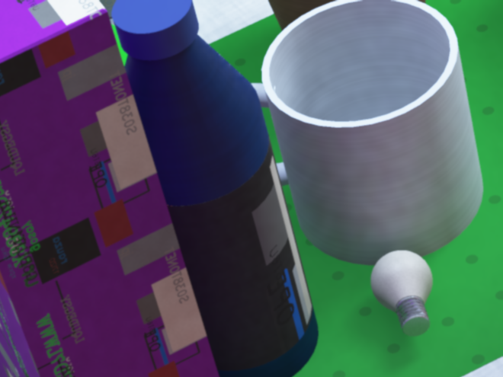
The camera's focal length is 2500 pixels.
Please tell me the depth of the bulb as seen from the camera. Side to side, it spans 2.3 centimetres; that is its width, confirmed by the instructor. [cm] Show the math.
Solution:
Real span = 2.3 cm (as stated)
Edges: (372, 291), (428, 294)
Apparent span = sqrt((428 - 372)^2 + (294 - 291)^2) = 56 px
Distance from the camera = focal length * real span / apparent span = 2500 * 2.3 / 56 = 102.7 cm
